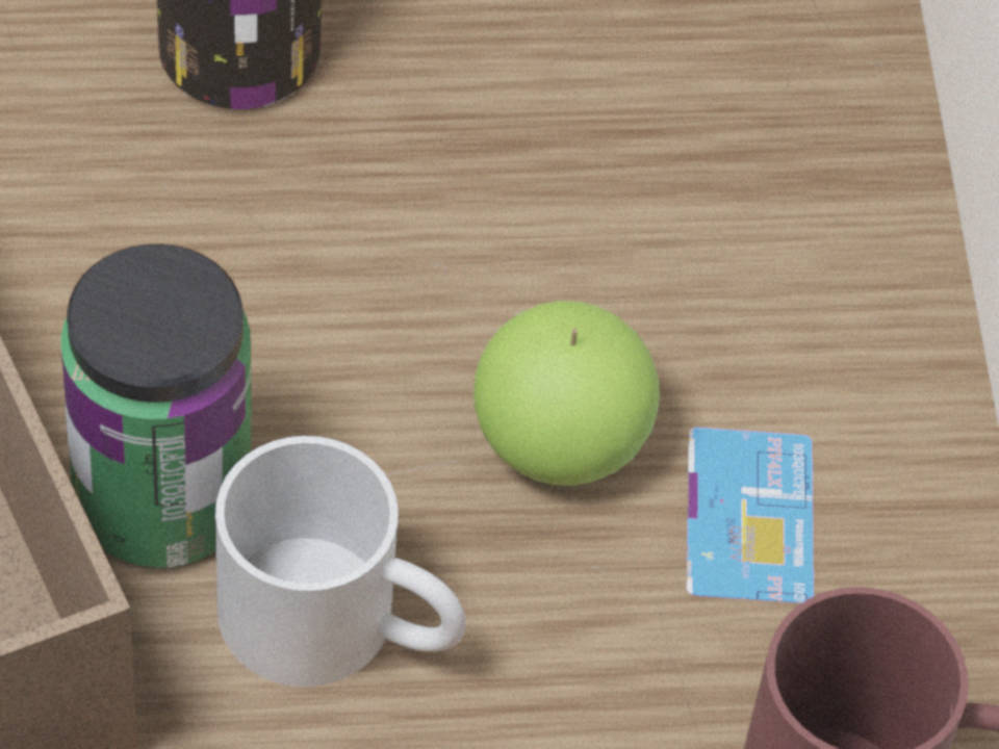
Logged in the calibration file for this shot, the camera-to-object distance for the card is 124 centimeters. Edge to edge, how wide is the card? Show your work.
Distance = 124.0 cm, as given
Edges: (687, 514), (811, 516)
Size in the image = √((811 - 687)² + (516 - 514)²) = 124 px
Focal length ≈ 3430 px
Actual size = distance × size in the image / focal length = 124.0 × 124 / 3430 = 4.5 cm
